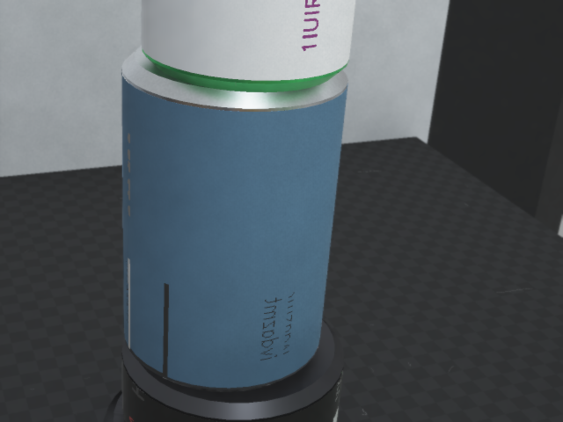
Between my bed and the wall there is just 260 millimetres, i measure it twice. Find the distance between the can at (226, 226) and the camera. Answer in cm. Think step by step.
Actual span ≈ 7.1 cm
Opposite edges: (123, 212), (330, 235)
Span in pixels = √((330 - 123)² + (235 - 212)²) = 208 px
Focal length ≈ 870 px
Distance = focal length · actual span / span in pixels = 870 · 7.1 / 208 = 29.7 cm
